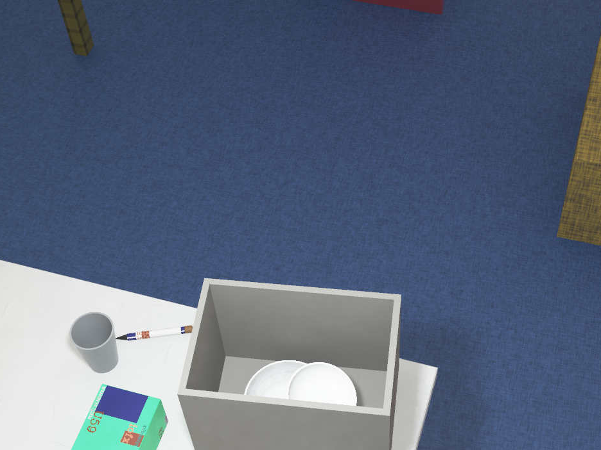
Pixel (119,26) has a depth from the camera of 3.21 m.
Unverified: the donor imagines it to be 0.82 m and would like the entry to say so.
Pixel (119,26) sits 3.21 m from the camera.
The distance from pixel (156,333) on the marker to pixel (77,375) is 0.15 m.
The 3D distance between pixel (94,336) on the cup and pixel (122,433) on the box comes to 0.22 m.
